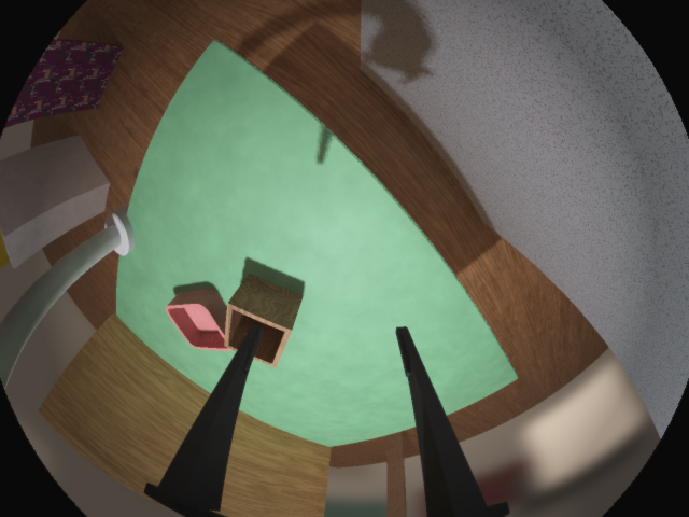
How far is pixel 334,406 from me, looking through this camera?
Depth: 49 cm.
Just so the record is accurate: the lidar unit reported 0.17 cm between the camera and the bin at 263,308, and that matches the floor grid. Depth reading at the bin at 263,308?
That 0.17 cm doesn't fit this picture. I'd estimate 26.7 cm.
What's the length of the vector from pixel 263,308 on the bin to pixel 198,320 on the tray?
Looks like 21.6 cm.
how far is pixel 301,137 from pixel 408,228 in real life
They're about 16.2 cm apart.
